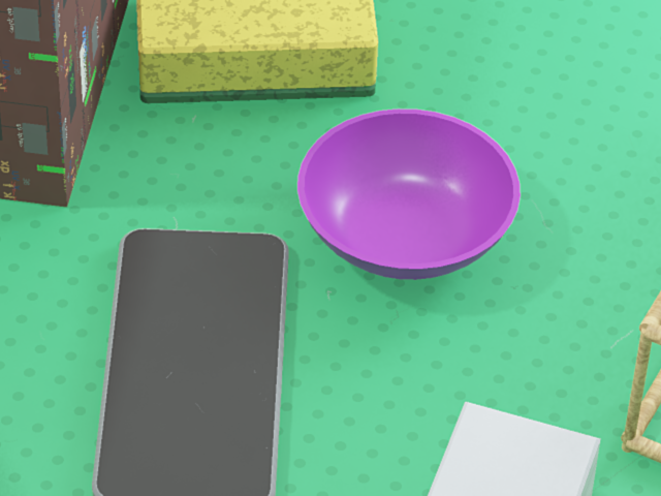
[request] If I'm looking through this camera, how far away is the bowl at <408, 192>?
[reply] About 121.1 cm from the camera.
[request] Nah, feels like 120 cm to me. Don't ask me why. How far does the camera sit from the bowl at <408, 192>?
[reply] Looks like 121.1 cm.
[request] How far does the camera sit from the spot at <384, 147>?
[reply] Its depth is about 121.4 cm.
